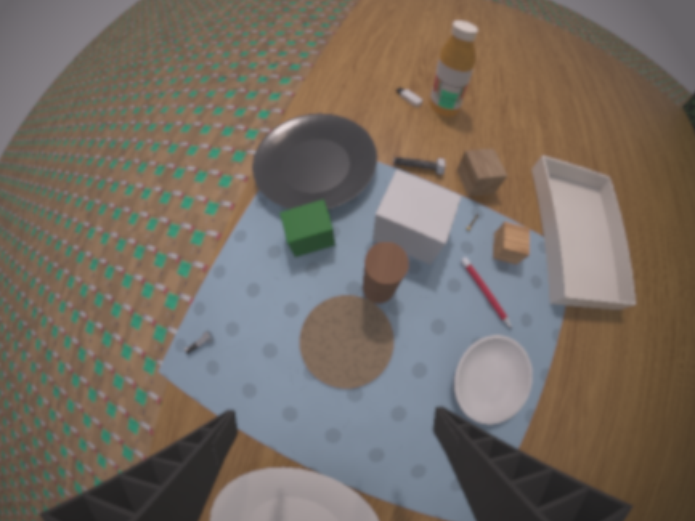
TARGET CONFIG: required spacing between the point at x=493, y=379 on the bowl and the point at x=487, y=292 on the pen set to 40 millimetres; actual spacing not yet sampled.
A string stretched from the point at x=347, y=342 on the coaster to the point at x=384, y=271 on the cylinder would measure 95 millimetres.
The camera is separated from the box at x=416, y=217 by 271 millimetres.
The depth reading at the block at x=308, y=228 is 289 millimetres.
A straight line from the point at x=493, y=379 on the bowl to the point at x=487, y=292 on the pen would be 91 millimetres long.
